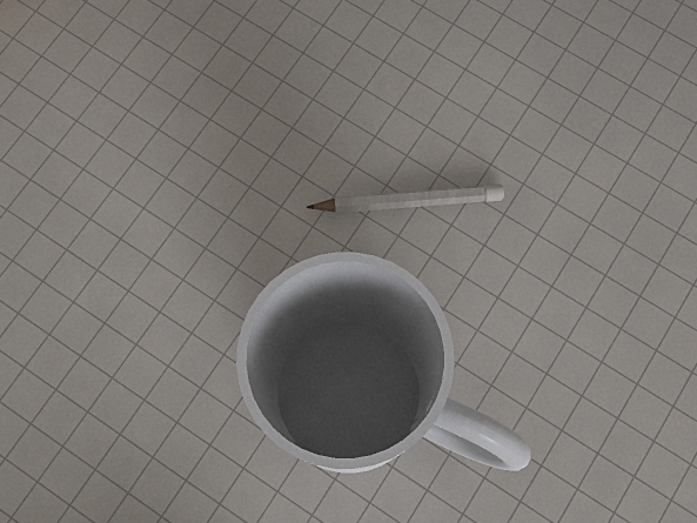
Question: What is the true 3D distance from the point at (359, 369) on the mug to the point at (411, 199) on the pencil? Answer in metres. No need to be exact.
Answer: 0.08 metres

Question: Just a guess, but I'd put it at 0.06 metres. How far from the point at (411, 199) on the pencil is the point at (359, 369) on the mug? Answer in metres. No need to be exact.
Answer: 0.08 metres

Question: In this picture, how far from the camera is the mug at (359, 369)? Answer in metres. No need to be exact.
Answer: 0.36 metres

